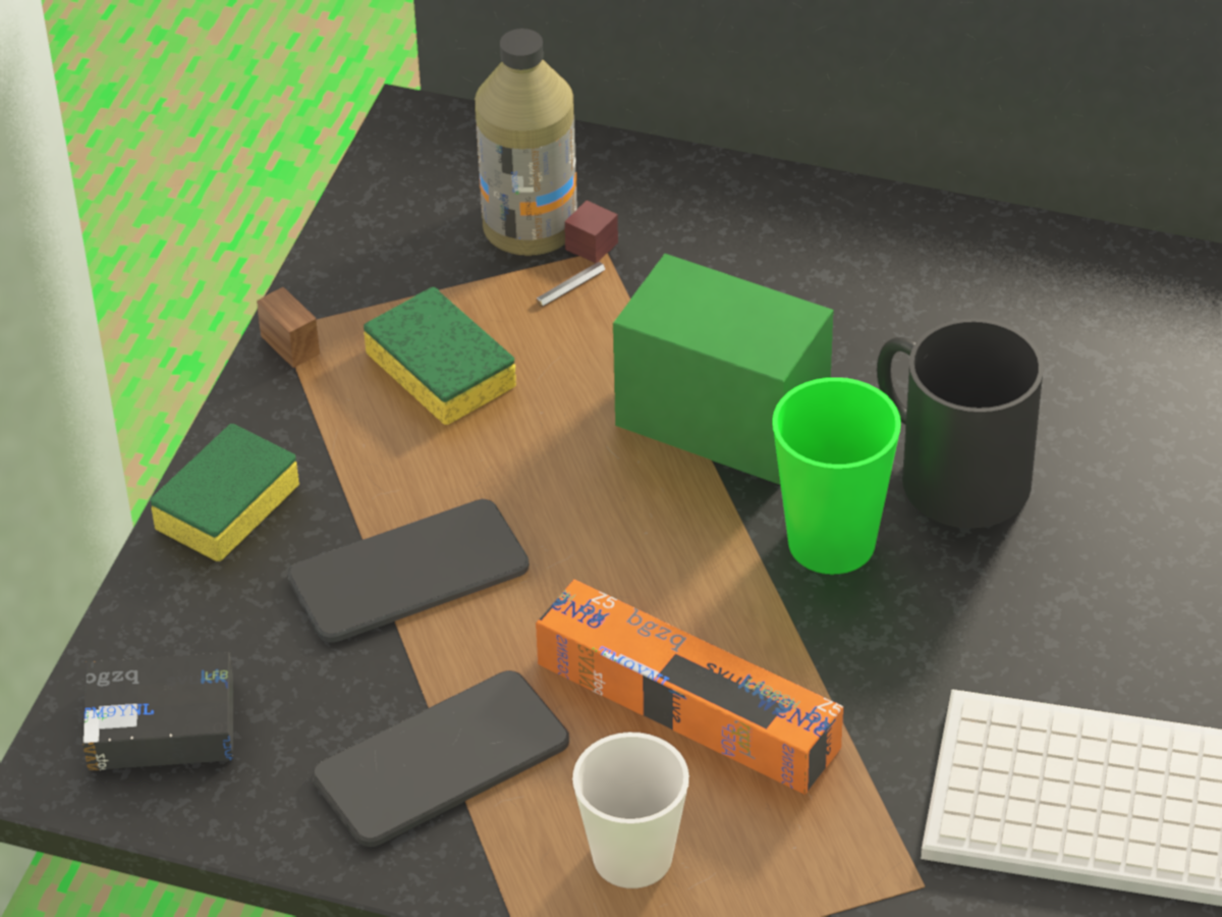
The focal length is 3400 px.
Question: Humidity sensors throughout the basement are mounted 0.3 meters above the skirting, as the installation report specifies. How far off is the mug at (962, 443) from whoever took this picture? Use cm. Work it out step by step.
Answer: Real size ≈ 13.9 cm
Opposite edges: (948, 322), (997, 522)
Size in the image = √((997 − 948)² + (522 − 322)²) = 206 px
Distance = focal length × real size ÷ size in the image = 3400 × 13.9 ÷ 206 = 229.4 cm
